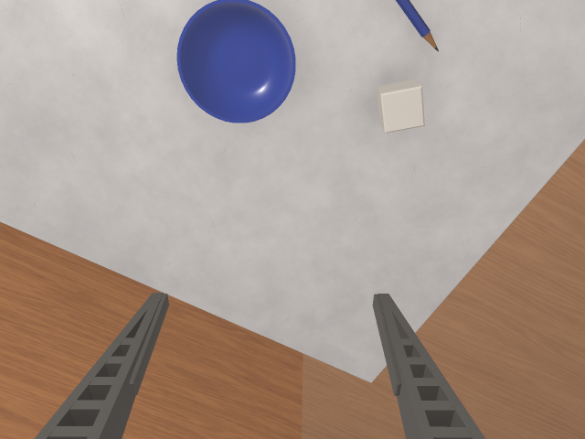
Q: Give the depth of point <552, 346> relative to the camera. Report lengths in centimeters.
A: The camera is 141 centimetres from point <552, 346>.
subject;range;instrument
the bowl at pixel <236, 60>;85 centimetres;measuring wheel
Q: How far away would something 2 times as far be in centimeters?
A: That would be 170 centimetres.
